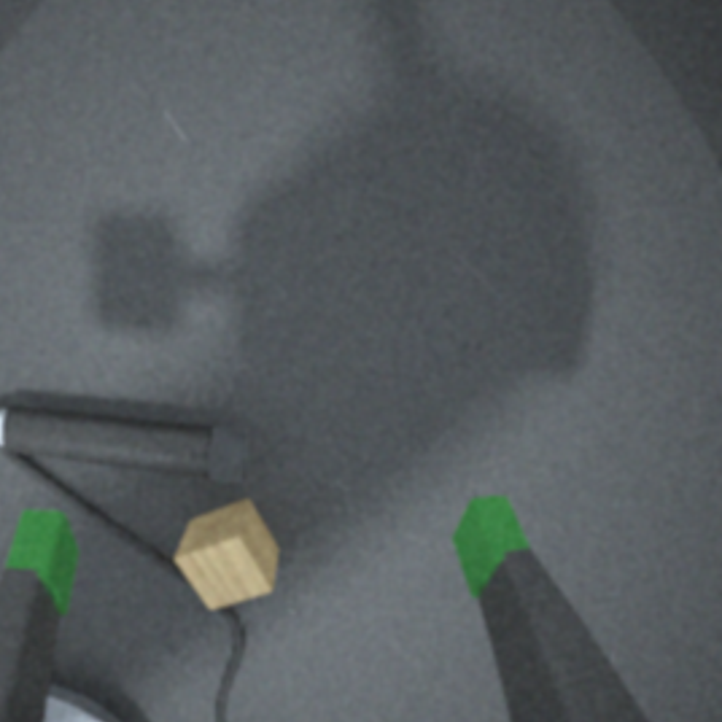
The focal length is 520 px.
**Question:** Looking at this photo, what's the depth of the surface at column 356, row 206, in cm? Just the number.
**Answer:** 16.8

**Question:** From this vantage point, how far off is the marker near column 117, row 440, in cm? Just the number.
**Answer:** 16.5

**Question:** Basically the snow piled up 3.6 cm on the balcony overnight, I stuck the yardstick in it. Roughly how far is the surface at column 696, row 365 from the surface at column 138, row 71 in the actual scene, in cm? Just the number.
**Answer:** 24

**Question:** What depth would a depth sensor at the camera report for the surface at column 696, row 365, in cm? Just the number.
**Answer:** 19.4

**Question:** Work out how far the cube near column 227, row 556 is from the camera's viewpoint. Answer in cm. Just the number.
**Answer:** 17

